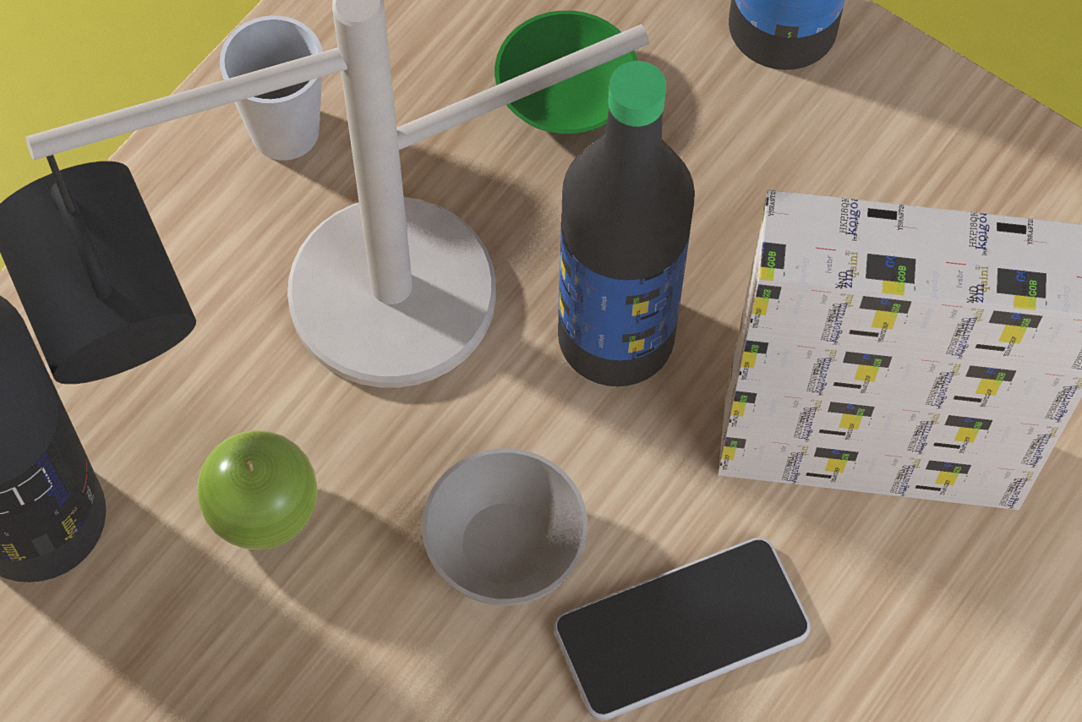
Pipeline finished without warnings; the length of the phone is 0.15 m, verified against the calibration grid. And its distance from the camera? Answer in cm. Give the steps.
Physical span = 15.0 cm (as stated)
Endpoints: (571, 671), (790, 583)
Span in pixels = √((790 - 571)² + (671 - 583)²) = 236 px
Focal length ≈ 2230 px
Depth = focal length × physical span / span in pixels = 2230 × 15.0 / 236 = 141.7 cm
